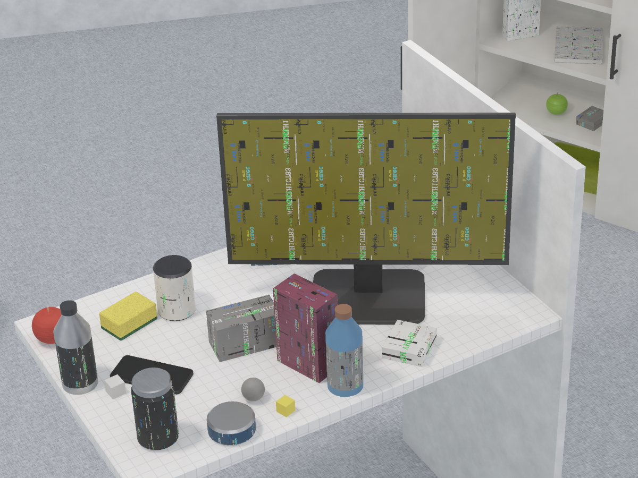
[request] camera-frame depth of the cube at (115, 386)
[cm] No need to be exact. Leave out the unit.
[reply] 284
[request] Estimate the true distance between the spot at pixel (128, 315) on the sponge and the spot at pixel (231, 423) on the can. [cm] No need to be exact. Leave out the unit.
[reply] 37
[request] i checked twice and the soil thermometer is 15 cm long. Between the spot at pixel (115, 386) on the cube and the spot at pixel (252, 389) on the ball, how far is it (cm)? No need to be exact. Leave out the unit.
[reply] 25
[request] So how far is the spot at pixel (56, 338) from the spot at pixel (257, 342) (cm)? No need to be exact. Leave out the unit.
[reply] 38
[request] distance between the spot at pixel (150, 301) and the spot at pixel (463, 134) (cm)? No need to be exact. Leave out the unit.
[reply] 69
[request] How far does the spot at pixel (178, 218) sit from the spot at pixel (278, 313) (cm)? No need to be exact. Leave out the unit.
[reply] 185
